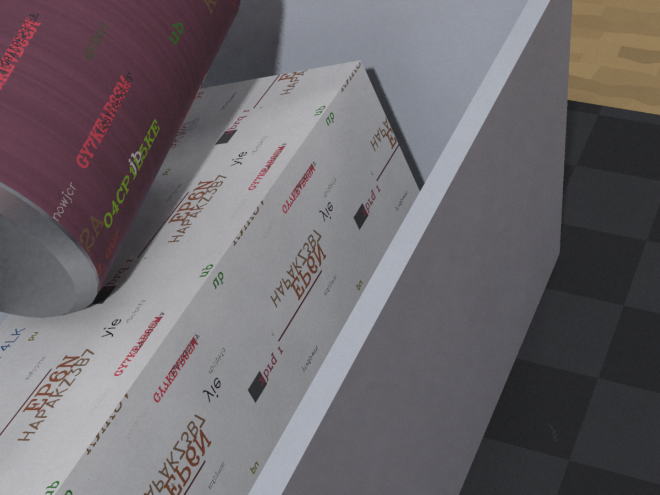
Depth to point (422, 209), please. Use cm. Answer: 28.3cm.
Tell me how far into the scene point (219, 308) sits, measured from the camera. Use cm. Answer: 32cm.
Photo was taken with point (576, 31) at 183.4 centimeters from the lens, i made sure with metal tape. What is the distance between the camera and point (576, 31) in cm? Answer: 183.4cm.
